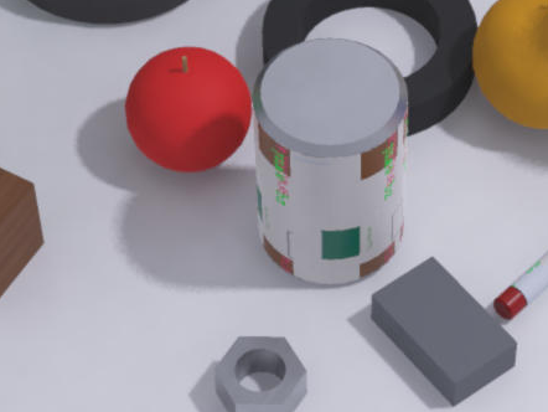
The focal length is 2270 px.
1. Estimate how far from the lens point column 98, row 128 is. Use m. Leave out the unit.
1.206
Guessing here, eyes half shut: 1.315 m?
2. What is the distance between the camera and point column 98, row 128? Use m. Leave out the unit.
1.206
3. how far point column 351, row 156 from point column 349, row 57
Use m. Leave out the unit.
0.057
